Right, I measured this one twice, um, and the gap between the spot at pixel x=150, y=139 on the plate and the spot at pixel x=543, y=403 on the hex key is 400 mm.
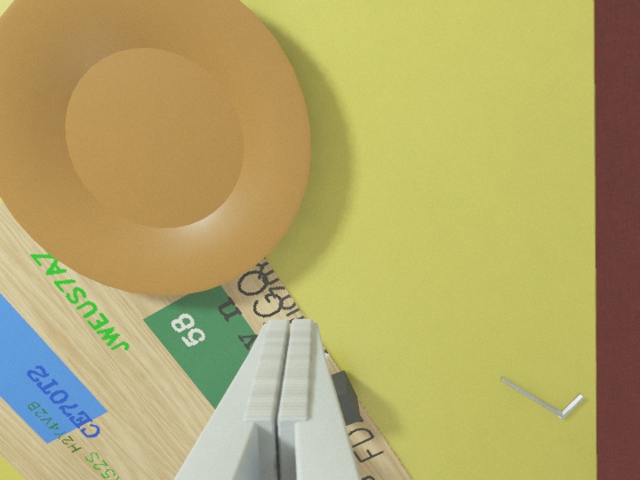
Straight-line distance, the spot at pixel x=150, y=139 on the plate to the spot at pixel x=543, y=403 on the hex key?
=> 400 mm
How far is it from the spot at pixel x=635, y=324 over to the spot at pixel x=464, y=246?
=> 1589 mm
